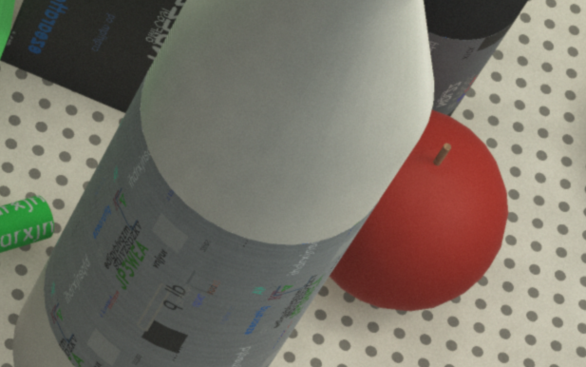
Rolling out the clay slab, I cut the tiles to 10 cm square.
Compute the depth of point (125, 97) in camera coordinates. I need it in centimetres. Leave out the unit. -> 128
